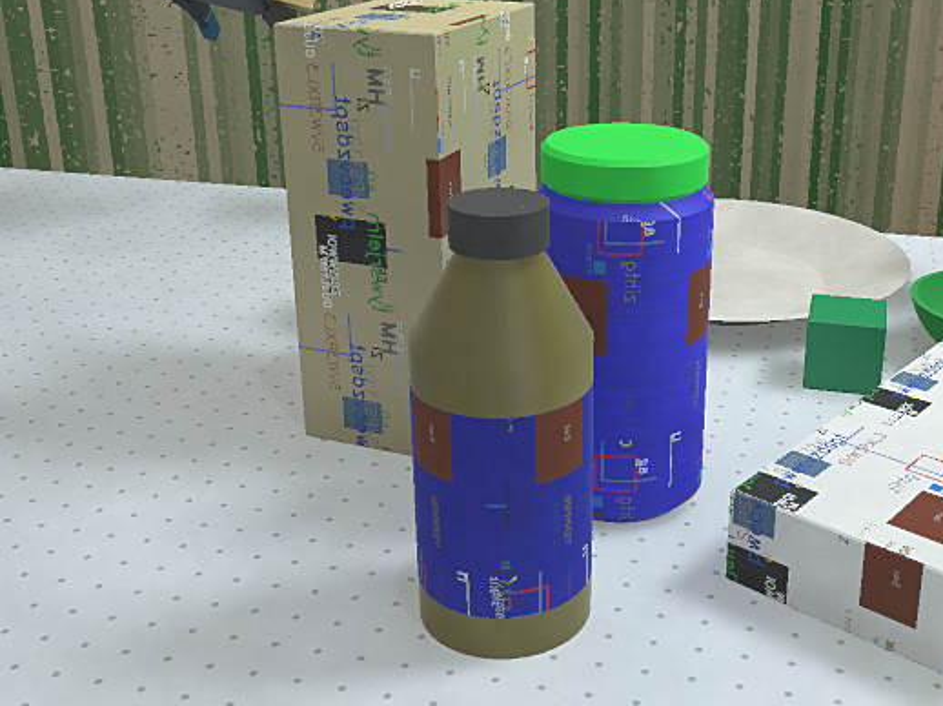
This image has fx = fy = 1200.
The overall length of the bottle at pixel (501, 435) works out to 14.4cm.
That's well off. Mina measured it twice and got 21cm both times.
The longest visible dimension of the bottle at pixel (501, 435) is 21cm.
